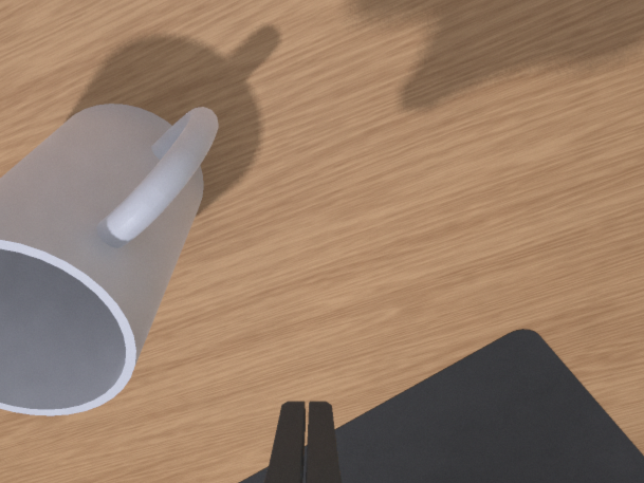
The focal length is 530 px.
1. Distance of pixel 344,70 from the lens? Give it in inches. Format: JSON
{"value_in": 8.7}
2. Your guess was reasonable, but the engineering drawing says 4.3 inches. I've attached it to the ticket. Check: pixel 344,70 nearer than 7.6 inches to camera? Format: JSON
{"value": true}
